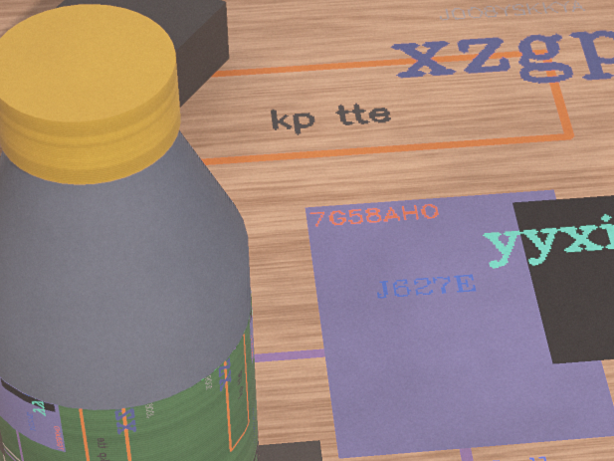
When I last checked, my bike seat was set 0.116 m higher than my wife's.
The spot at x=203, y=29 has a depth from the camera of 0.499 m.
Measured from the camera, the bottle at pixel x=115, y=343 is 0.307 m away.
